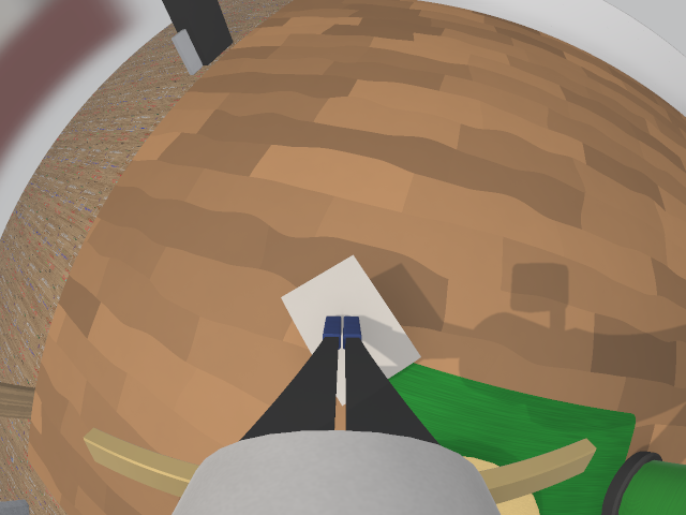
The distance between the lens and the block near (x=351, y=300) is 6.7 inches.
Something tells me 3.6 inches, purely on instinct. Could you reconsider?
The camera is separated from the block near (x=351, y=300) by 6.7 inches.
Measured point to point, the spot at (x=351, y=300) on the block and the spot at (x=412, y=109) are 10.4 inches apart.
